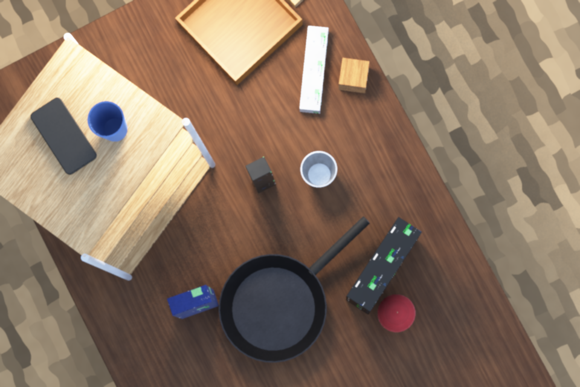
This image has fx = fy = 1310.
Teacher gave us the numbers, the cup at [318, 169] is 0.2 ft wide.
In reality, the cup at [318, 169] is 0.2 ft wide.
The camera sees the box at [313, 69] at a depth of 7.5 ft.
